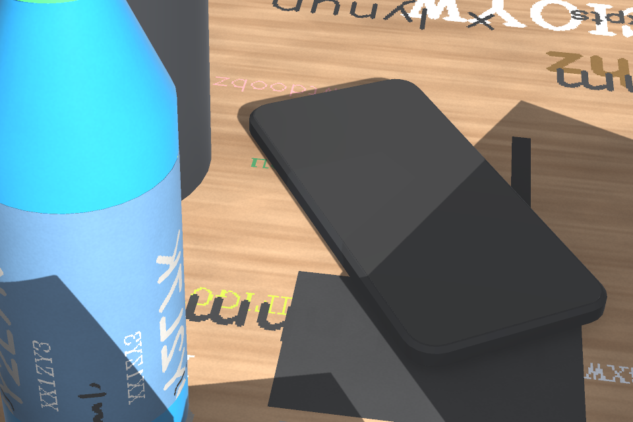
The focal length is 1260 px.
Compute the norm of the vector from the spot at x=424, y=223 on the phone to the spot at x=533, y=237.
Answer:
~3.7 cm
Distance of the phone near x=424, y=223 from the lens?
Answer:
~42.7 cm
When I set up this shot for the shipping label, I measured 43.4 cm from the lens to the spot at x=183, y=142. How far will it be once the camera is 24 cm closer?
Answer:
19.4 cm
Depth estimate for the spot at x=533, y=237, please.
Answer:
~42.3 cm
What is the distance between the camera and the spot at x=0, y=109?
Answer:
~28.1 cm
